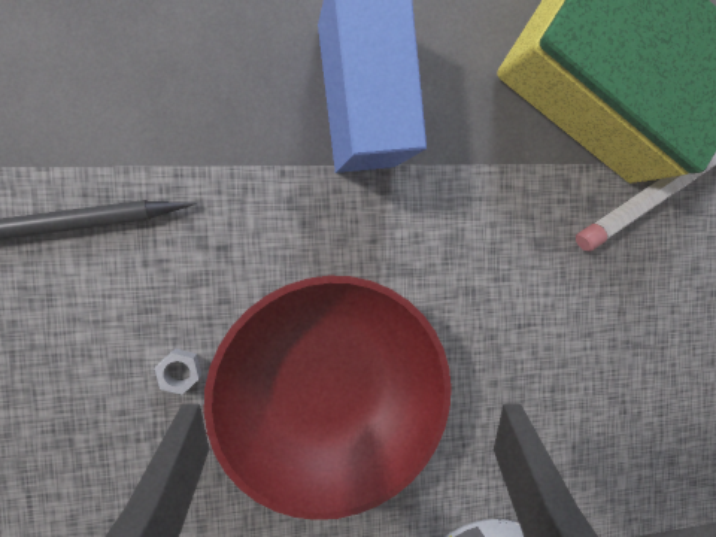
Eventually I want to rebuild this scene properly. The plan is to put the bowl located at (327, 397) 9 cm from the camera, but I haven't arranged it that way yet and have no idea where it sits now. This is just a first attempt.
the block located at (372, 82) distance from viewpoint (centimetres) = 16
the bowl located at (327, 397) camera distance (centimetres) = 20
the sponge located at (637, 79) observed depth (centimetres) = 18
